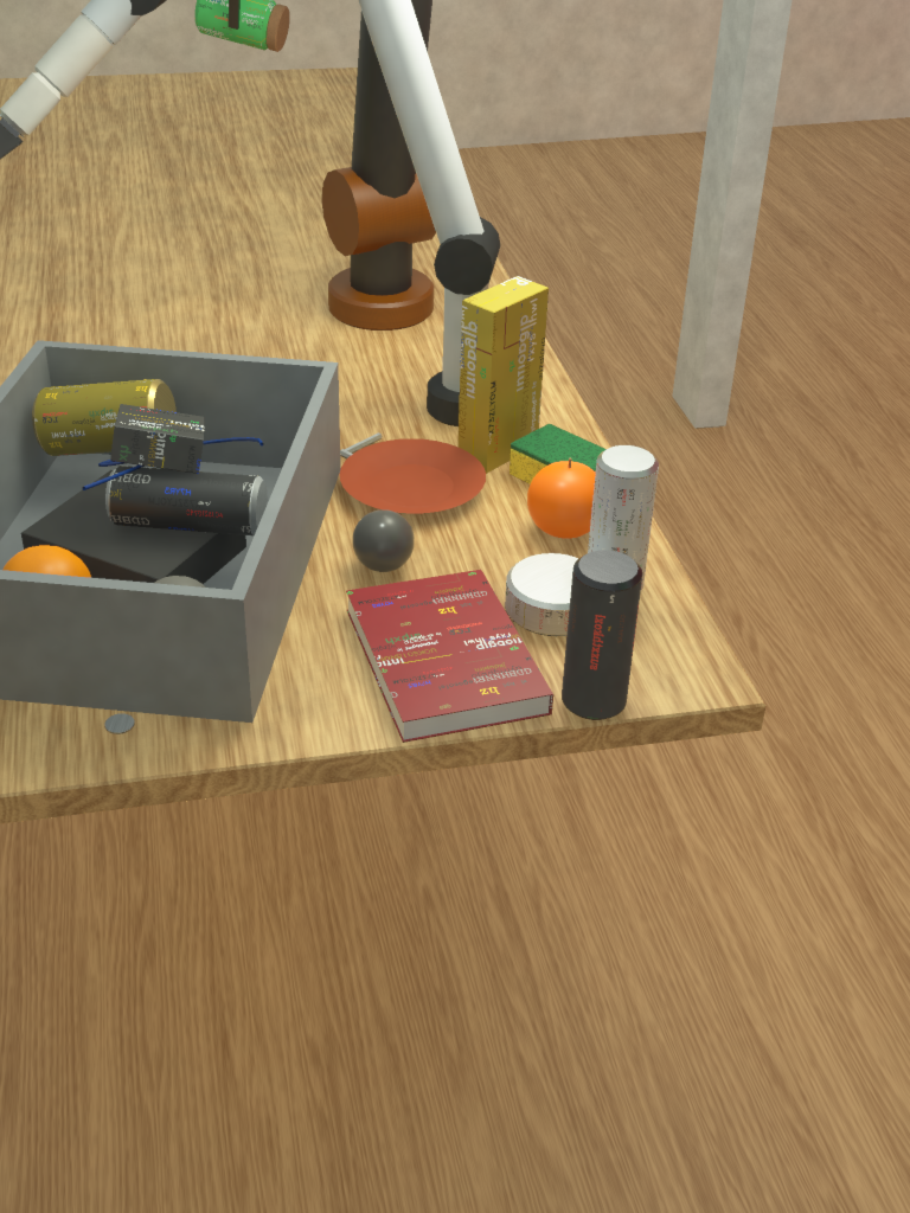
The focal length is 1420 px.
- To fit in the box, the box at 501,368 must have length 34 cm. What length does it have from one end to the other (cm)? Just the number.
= 18.7
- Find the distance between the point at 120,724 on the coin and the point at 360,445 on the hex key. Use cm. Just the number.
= 47.5
